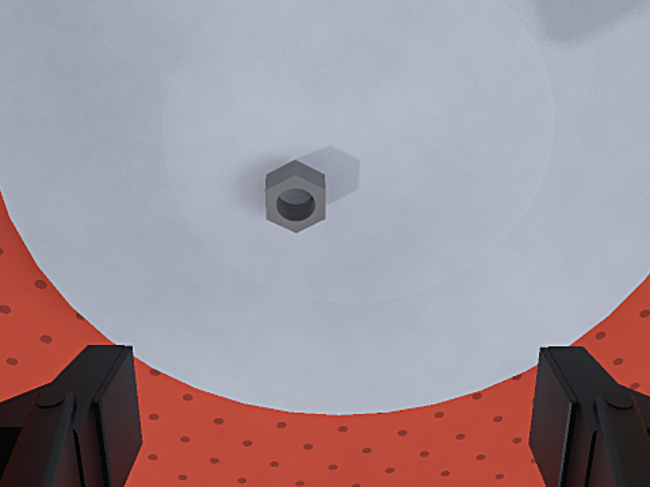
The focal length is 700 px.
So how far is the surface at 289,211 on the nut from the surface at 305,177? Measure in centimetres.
1.7 centimetres

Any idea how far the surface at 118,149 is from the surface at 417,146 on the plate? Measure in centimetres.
9.4 centimetres

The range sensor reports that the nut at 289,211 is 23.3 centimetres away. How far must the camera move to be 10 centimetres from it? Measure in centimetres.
13.3 centimetres

